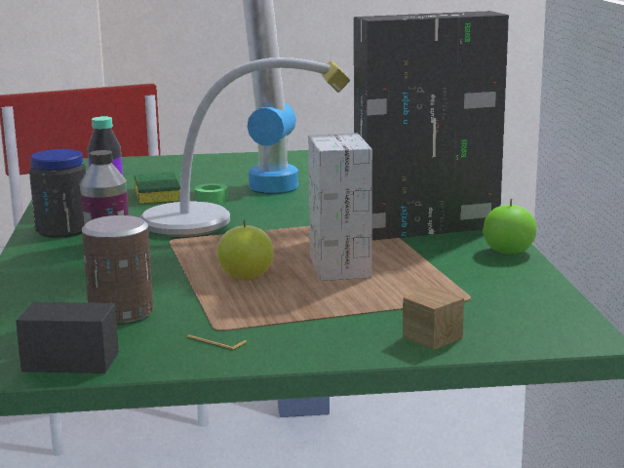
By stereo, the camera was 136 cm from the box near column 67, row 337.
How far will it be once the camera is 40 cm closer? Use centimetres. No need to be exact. 96
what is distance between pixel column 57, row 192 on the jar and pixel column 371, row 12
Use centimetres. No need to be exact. 345
